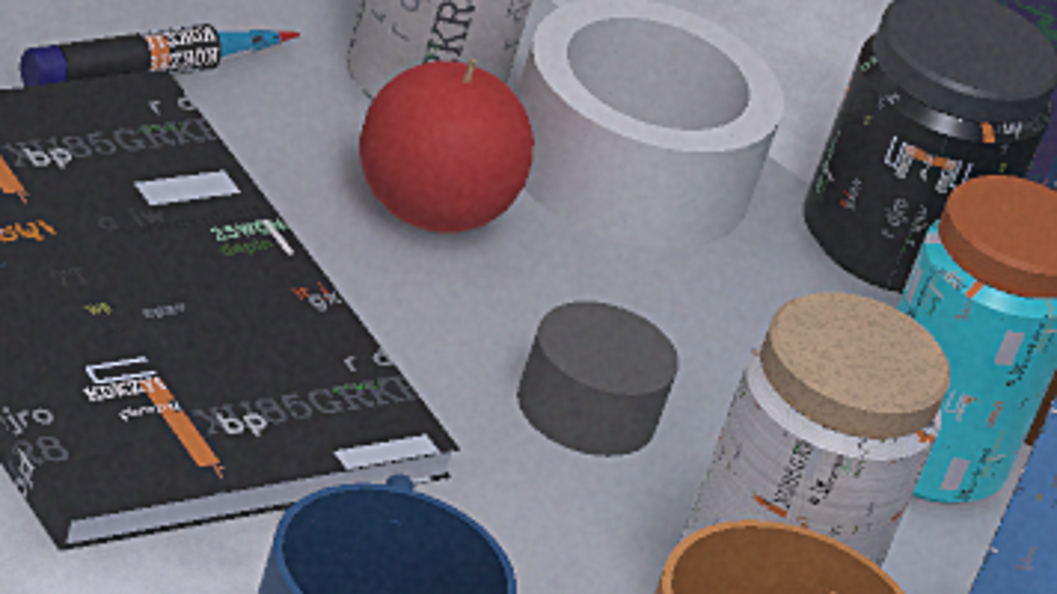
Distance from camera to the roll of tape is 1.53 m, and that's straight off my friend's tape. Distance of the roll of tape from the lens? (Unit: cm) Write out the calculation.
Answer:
Distance from the camera = 153.0 cm (your figure)
There's nothing to calculate: the depth is 153.0 cm.
